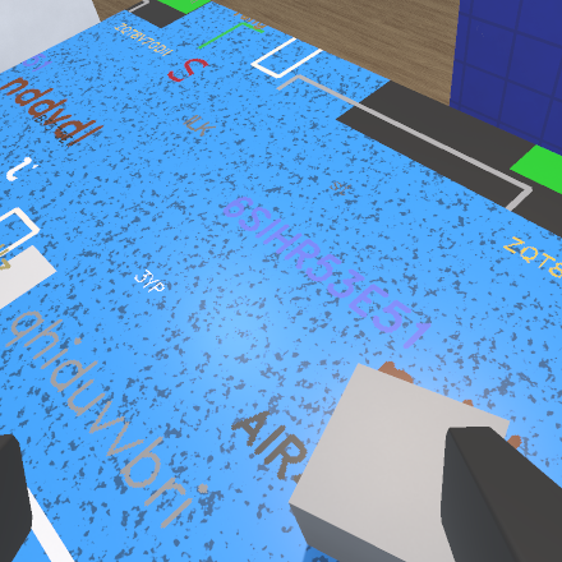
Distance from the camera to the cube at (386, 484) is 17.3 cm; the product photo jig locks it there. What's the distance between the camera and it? 17.3 cm.
